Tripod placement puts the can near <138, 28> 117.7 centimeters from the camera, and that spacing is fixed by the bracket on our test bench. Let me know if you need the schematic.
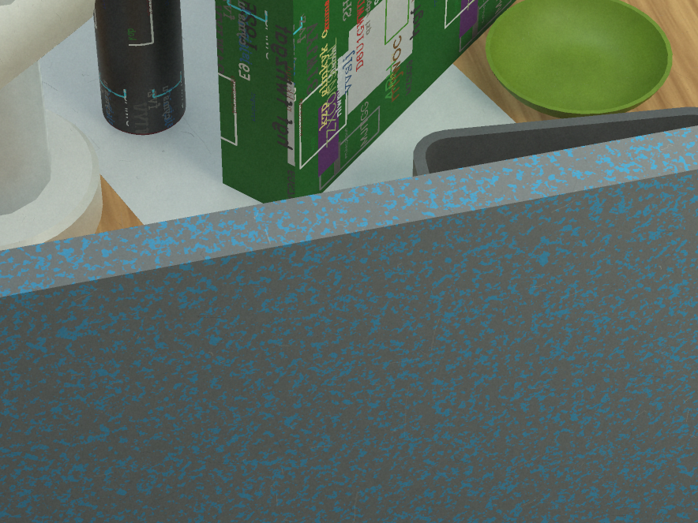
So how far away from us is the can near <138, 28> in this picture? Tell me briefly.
The answer is 117.7 centimeters.

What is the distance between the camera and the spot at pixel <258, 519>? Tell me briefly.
71.4 centimeters from the camera.

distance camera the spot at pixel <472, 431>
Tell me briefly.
71.1 centimeters.

